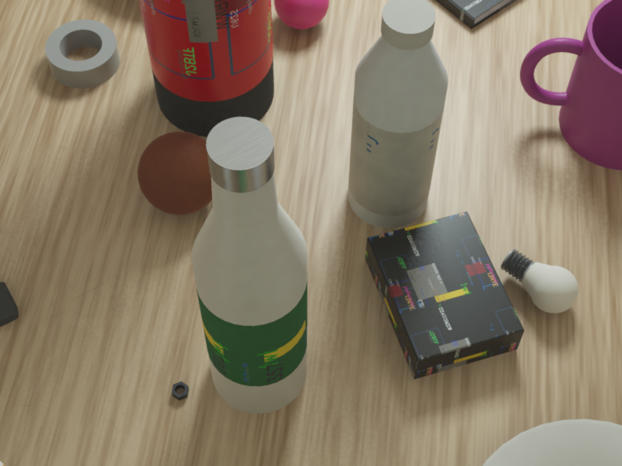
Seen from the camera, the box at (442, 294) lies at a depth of 64.9cm.
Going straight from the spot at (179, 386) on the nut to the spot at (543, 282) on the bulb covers 23.8cm.
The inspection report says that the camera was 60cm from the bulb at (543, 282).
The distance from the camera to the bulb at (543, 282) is 60cm.
